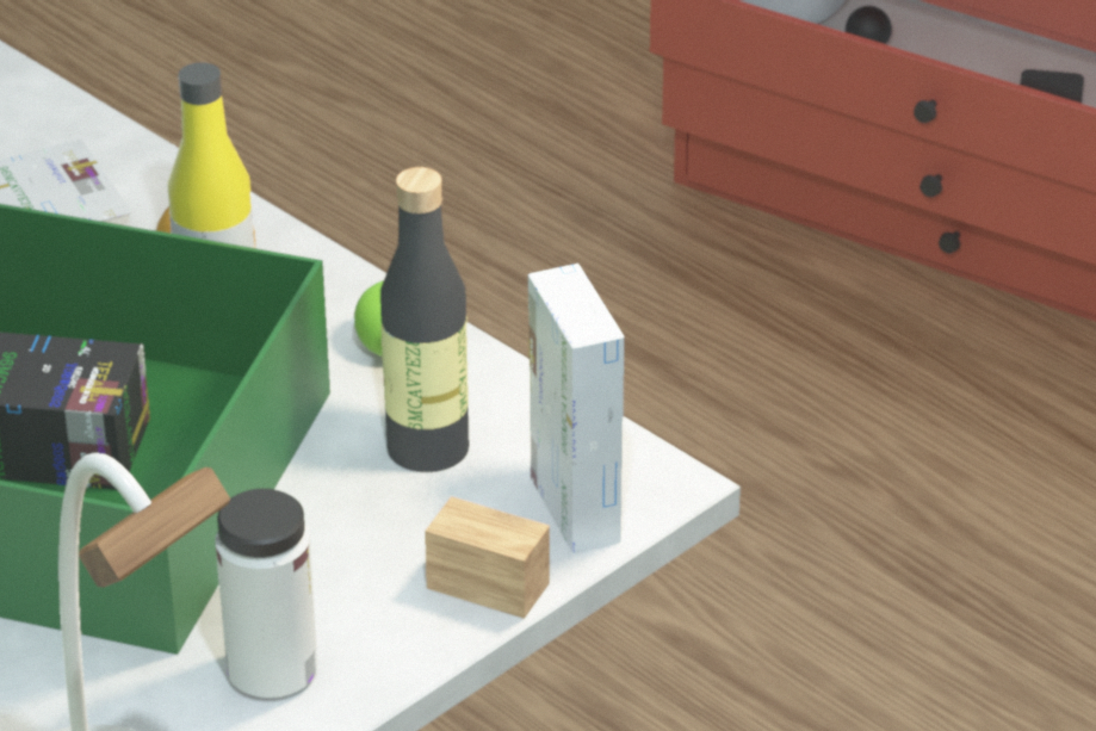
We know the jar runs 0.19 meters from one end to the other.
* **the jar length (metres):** 0.19
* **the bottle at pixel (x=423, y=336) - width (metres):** 0.08
